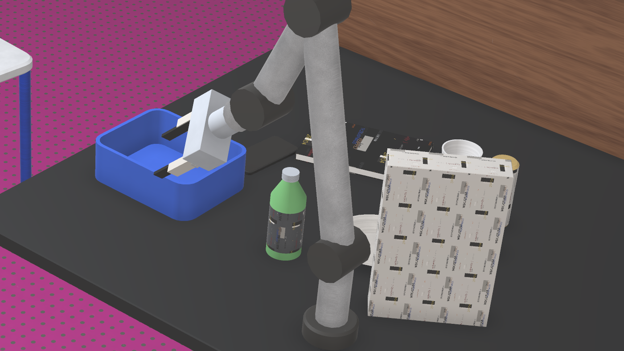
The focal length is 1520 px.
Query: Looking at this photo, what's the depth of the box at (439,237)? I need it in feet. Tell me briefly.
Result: 8 feet from the camera.
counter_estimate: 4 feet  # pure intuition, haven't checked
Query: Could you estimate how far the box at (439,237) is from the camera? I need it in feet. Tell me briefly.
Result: About 8 feet.
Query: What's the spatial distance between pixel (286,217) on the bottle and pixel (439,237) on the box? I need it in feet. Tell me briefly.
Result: The distance is about 1 foot.
